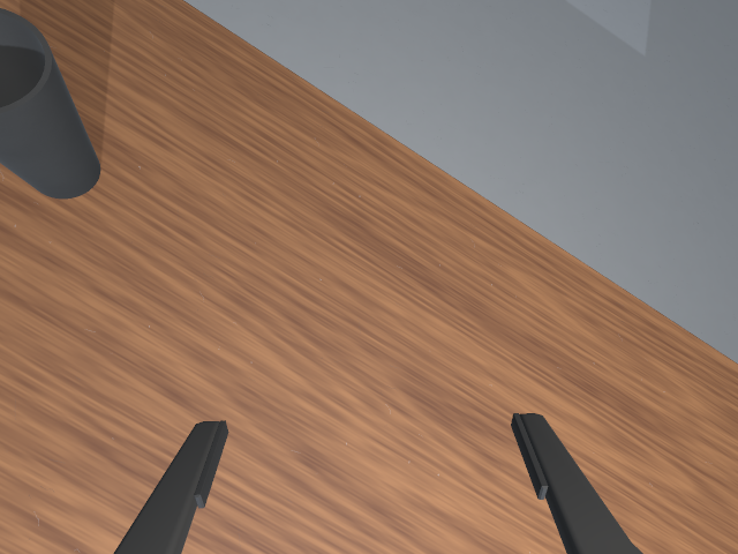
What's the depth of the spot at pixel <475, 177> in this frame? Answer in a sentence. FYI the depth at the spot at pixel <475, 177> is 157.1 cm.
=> The scene depth at the spot at pixel <475, 177> is 157.1 cm.
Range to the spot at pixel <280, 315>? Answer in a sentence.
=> The depth of the spot at pixel <280, 315> is 37.5 cm.
